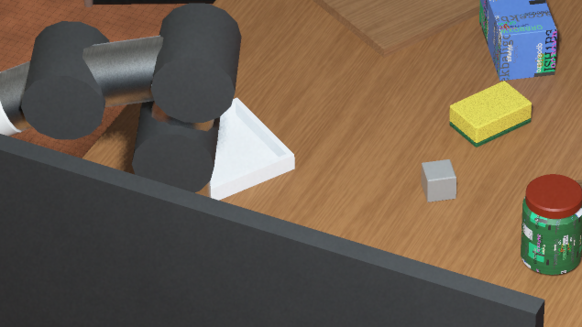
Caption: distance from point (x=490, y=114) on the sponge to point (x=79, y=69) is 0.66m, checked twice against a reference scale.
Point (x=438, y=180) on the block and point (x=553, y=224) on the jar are 0.22m apart.
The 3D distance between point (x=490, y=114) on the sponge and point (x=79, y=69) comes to 0.66m.
